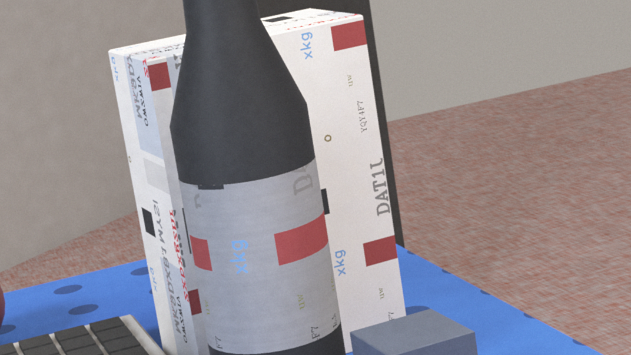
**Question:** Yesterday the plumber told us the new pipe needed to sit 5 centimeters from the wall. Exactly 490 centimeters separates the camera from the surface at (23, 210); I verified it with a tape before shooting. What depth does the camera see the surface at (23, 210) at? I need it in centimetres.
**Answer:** 490 centimeters

